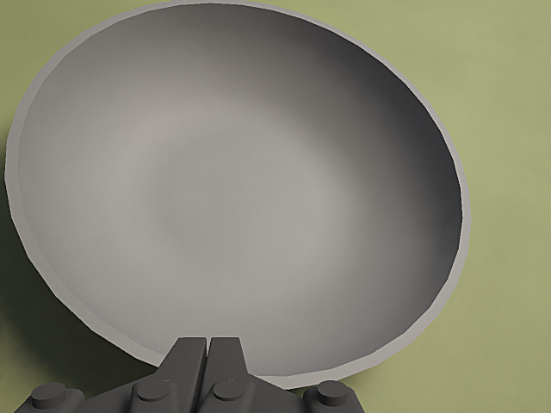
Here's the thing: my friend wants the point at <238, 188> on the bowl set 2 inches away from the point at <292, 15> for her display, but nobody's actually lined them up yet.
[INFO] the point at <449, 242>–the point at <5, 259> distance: 5 inches
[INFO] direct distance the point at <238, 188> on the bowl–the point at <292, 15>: 3 inches
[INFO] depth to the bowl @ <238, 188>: 7 inches
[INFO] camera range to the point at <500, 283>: 8 inches
